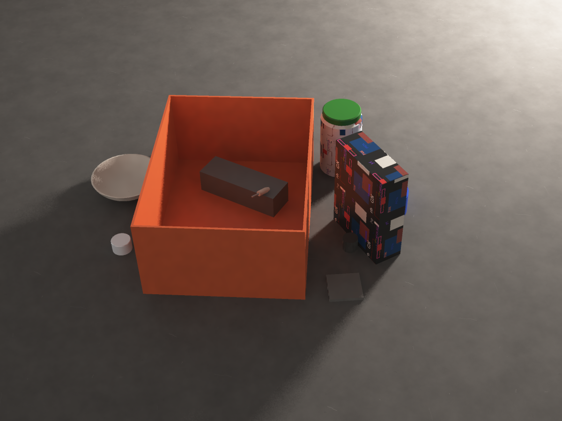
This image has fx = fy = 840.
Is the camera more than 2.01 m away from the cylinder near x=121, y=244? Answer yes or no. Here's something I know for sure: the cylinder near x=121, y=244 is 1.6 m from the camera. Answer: No.
